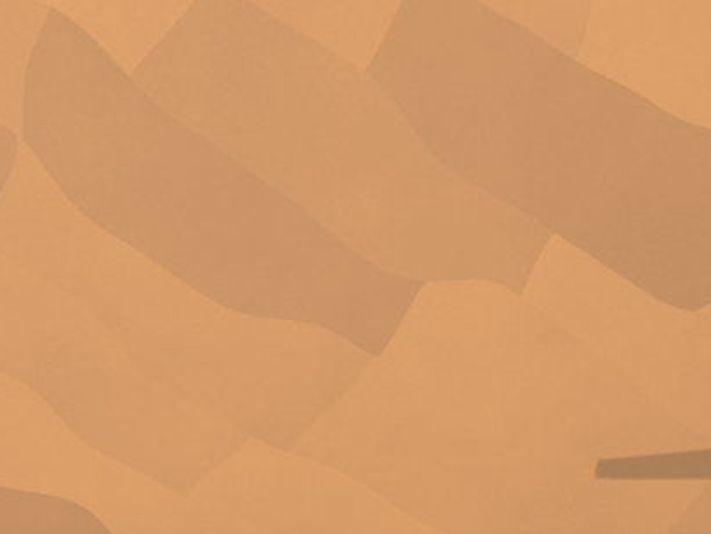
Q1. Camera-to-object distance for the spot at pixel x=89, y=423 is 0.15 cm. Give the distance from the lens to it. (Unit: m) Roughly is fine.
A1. Roughly 0.15 m. The 0.15 cm figure must have the wrong number or unit.

